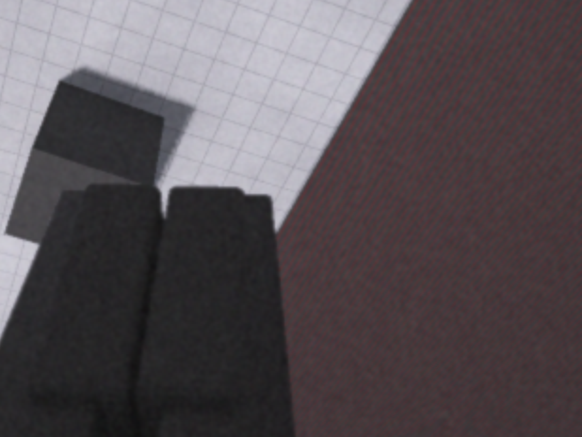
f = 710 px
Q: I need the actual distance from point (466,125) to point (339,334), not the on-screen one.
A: 476 mm
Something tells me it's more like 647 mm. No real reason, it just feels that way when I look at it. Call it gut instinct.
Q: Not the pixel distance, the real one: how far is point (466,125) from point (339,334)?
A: 476 mm
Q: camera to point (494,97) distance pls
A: 984 mm
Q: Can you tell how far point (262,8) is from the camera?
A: 232 mm
